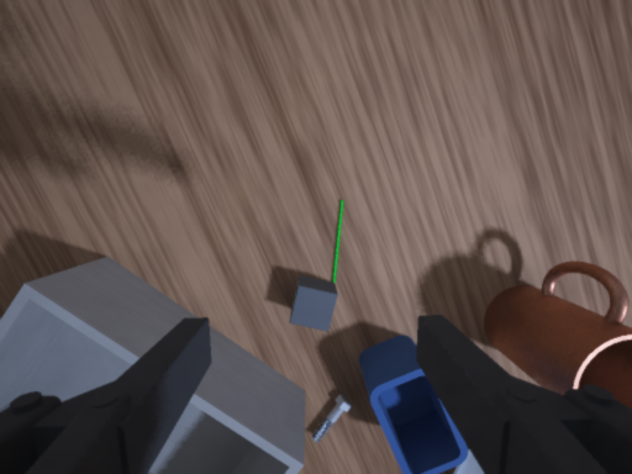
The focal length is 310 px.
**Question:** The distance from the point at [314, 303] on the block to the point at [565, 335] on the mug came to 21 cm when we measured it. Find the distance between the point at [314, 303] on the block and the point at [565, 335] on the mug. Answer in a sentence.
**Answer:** That's given as 21 cm.

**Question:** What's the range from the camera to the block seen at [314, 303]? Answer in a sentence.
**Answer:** It's 30 cm away.

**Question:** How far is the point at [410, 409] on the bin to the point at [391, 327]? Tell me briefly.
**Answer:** Straight line: 10 cm.

